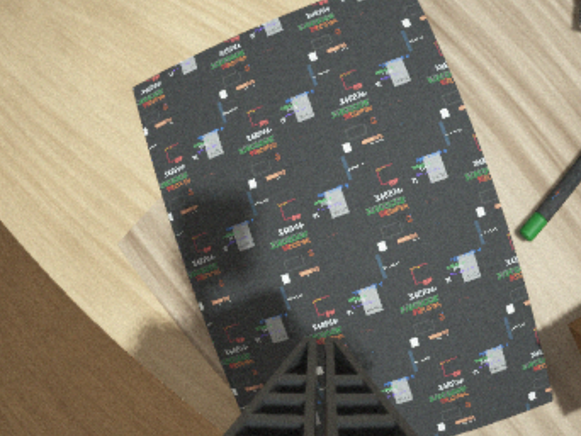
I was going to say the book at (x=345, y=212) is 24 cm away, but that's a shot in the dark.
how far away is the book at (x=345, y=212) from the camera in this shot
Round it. around 22 cm
